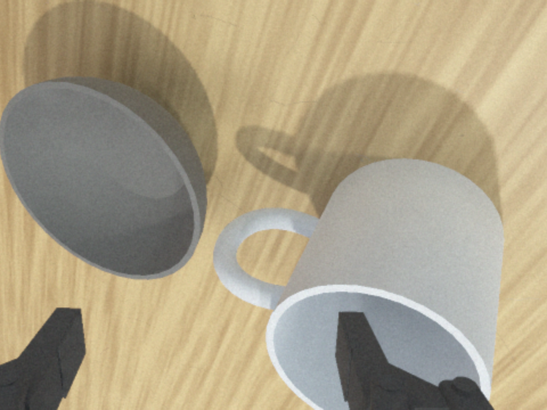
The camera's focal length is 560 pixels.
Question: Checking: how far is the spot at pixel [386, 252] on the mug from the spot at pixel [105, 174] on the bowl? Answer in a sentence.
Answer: From the spot at pixel [386, 252] on the mug to the spot at pixel [105, 174] on the bowl it is 178mm.

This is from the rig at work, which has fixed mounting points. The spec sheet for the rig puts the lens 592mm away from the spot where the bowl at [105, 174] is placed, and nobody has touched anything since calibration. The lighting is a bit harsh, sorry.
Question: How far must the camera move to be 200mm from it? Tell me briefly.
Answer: That would be 392mm.

